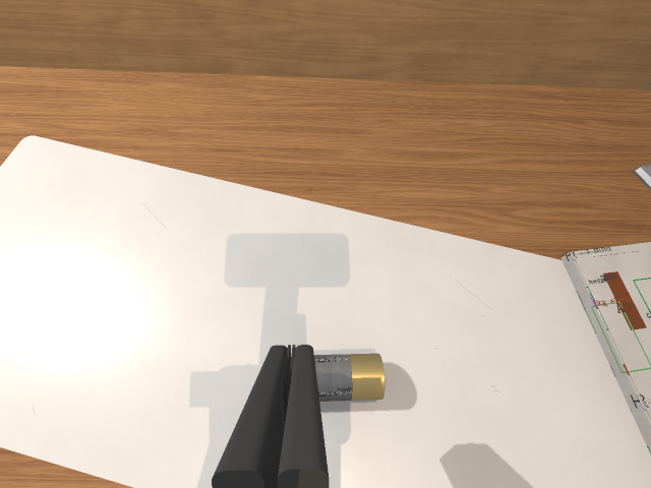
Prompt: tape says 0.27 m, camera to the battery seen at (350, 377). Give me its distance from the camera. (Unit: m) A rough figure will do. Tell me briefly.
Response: The battery seen at (350, 377) sits 0.27 m from the camera.

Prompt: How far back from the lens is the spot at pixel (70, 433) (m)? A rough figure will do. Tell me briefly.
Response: The spot at pixel (70, 433) sits 0.28 m from the camera.

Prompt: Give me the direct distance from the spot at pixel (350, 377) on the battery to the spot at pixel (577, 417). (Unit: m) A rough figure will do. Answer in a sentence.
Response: The straight-line distance between the spot at pixel (350, 377) on the battery and the spot at pixel (577, 417) is 0.2 m.

